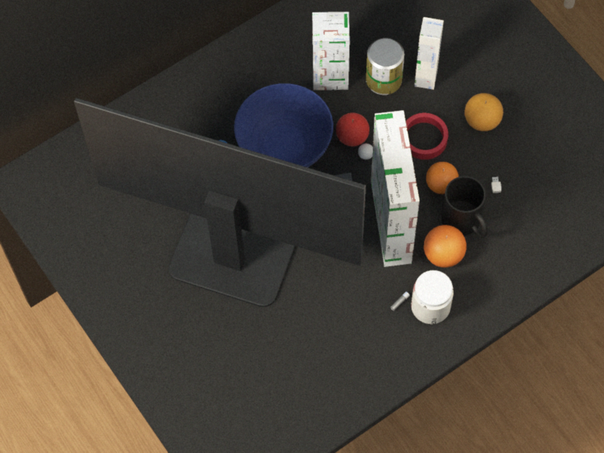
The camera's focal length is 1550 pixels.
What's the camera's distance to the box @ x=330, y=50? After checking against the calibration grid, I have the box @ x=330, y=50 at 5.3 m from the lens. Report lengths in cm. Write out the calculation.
Depth = 530.0 cm (from the question)
So the depth is 530.0 cm.
